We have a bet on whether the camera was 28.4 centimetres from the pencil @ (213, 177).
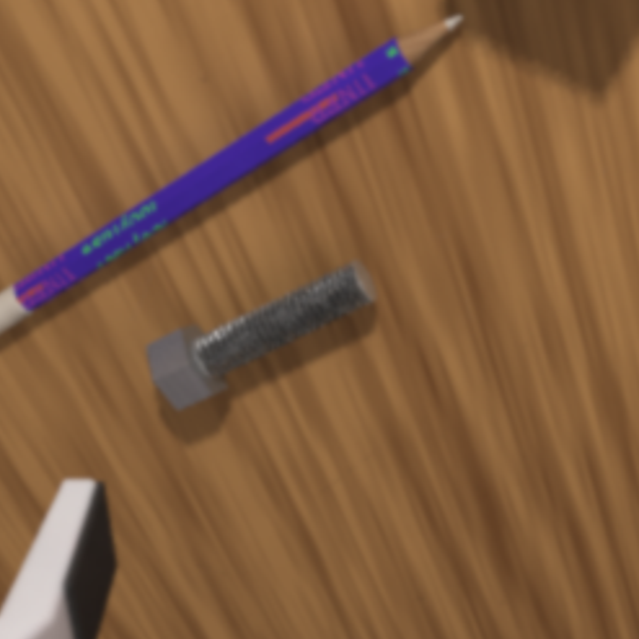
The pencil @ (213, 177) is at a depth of 29.4 centimetres.
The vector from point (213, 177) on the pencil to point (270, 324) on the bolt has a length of 4 centimetres.
